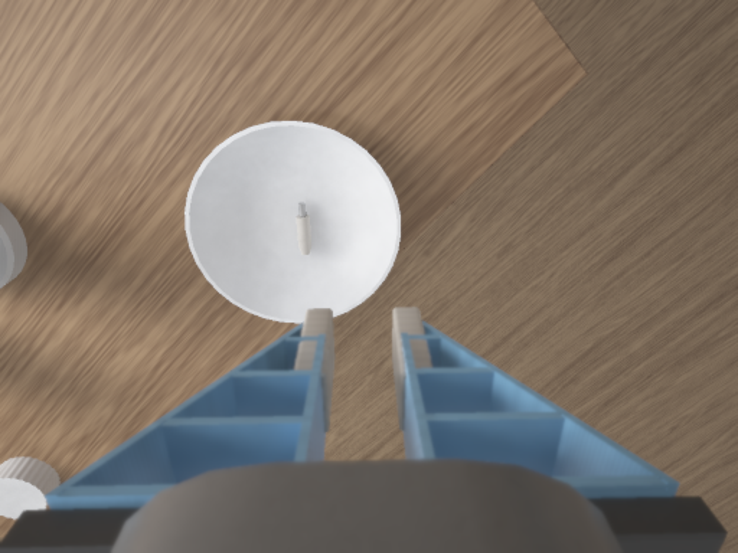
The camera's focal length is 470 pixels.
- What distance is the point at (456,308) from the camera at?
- 113.9cm
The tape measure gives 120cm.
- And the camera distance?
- 120cm
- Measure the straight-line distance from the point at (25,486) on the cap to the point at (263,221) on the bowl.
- 37.3cm
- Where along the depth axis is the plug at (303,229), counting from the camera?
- 38.5cm
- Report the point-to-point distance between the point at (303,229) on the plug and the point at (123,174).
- 14.7cm
